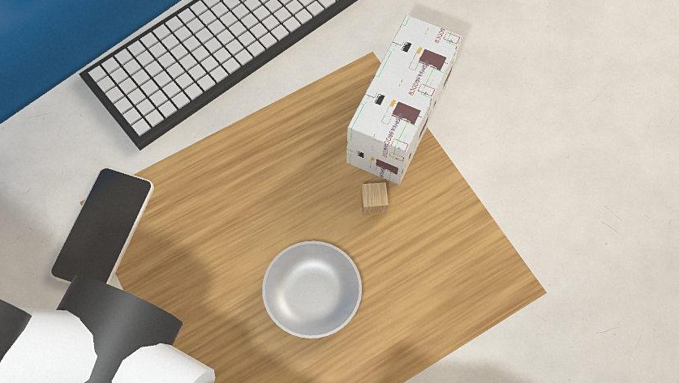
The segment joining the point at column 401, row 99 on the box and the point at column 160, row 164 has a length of 11.7 inches.
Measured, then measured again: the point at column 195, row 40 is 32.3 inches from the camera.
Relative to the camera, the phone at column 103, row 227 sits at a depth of 29.3 inches.
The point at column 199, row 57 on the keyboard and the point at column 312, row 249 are 10.3 inches apart.
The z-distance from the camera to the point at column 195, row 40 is 32.3 inches.
